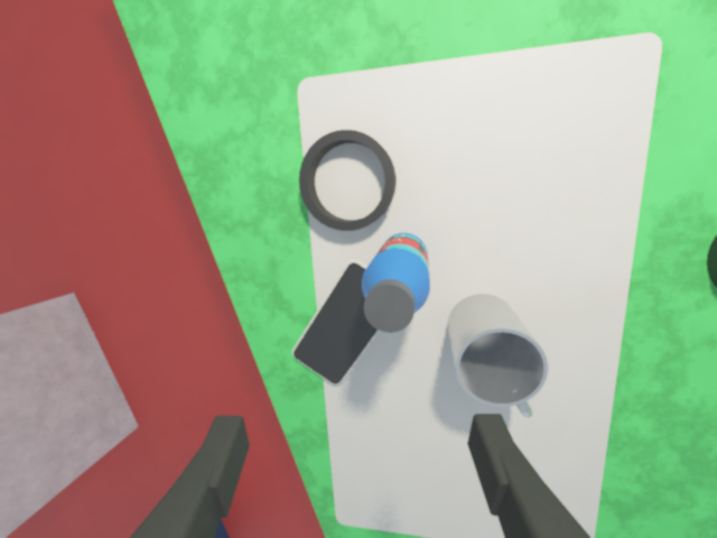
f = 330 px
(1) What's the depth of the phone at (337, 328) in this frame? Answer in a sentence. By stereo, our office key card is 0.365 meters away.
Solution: In camera coordinates, the phone at (337, 328) has a depth of 0.368 meters.
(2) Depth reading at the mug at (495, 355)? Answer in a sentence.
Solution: The z-distance from the camera to the mug at (495, 355) is 0.338 meters.
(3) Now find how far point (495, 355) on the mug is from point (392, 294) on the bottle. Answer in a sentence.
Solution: The straight-line distance between point (392, 294) on the bottle and point (495, 355) on the mug is 0.206 meters.
